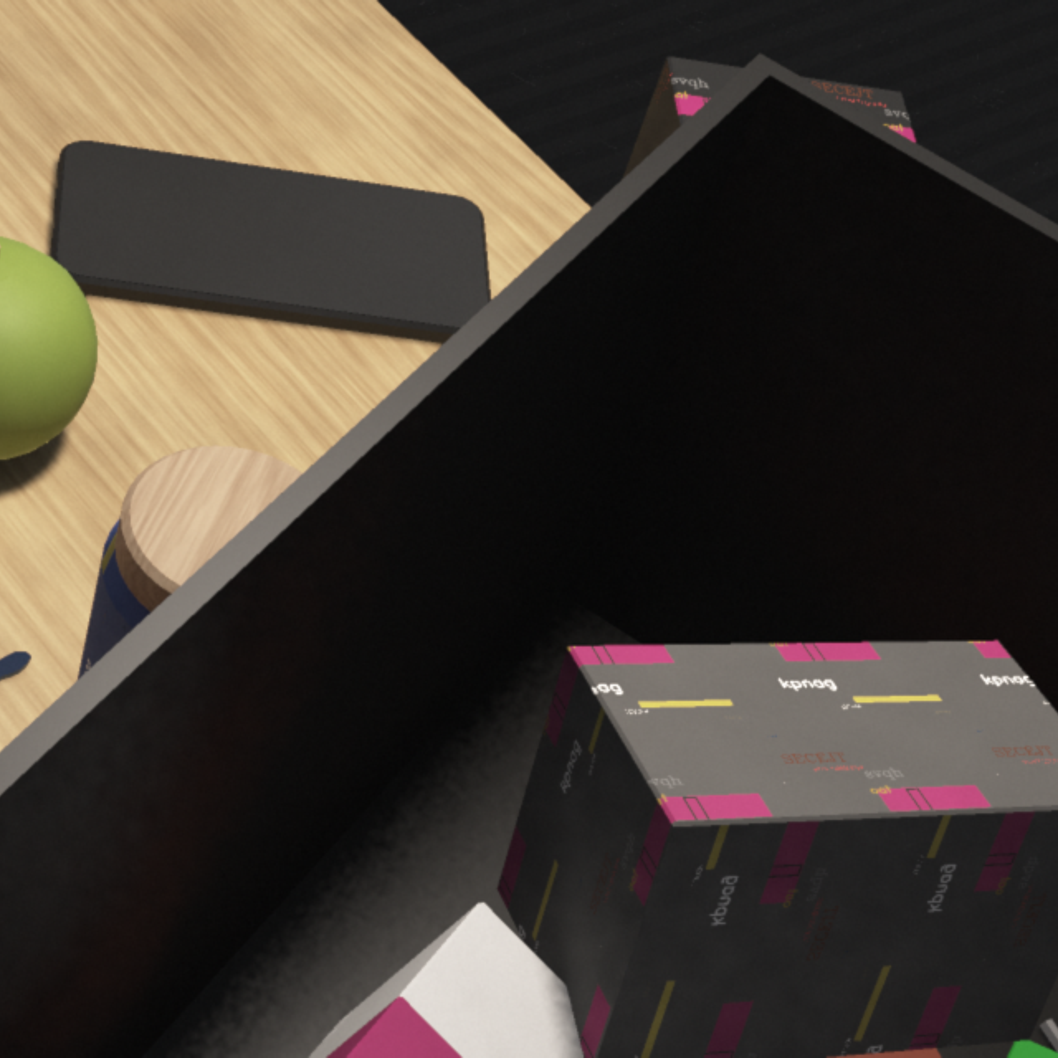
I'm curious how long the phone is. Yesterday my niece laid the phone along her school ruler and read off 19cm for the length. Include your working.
Actual size = 19.0 cm (your figure)
There's nothing to calculate: the length is 19.0 cm.
